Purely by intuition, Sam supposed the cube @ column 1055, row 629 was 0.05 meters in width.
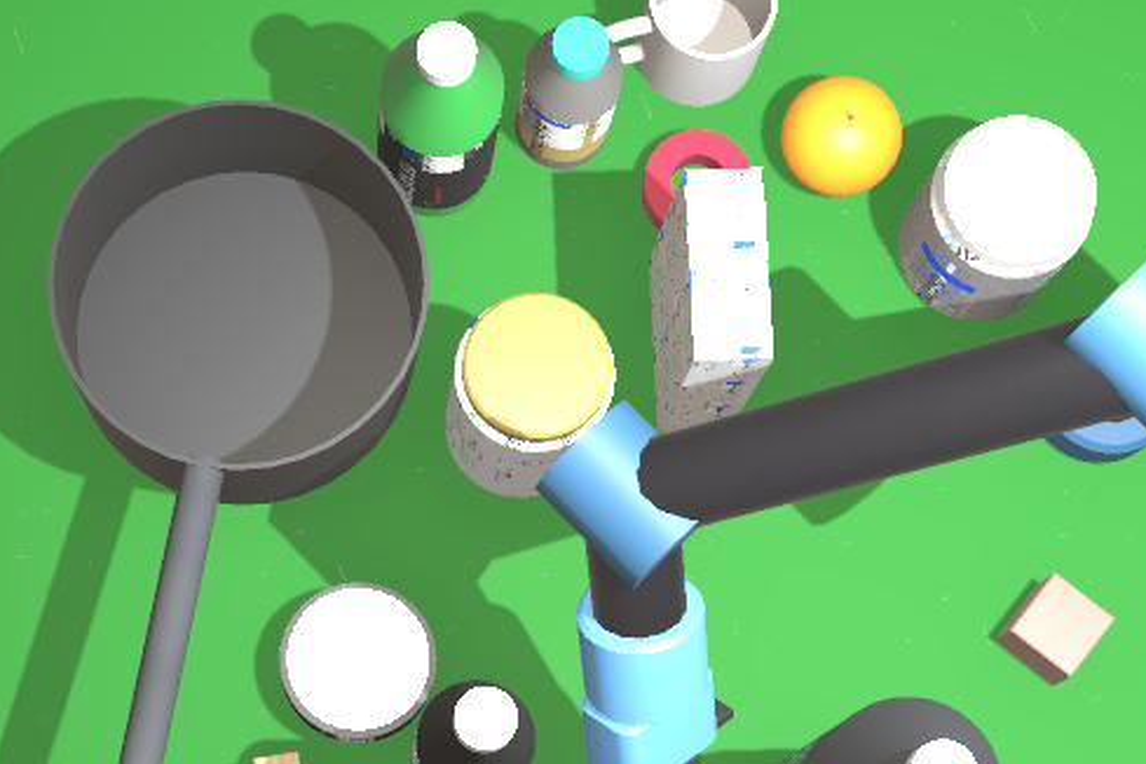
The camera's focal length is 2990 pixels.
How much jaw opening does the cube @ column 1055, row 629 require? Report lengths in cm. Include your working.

Depth ≈ 161.3 cm
Endpoints: (1022, 604), (1087, 654)
Apparent size = √((1087 − 1022)² + (654 − 604)²) = 82 px
True size = depth × apparent size ÷ focal length = 161.3 × 82 ÷ 2990 = 4.4 cm
